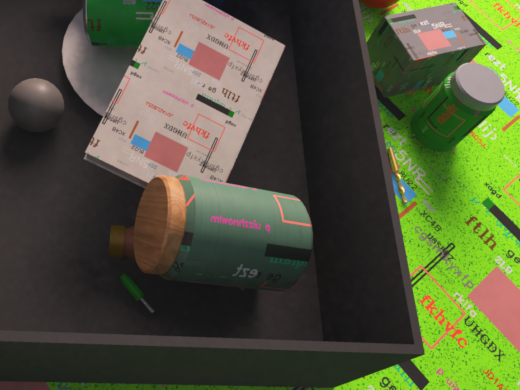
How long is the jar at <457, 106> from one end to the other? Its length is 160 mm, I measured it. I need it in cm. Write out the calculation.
Real size = 16.0 cm (your figure)
Answer: 16.0 cm
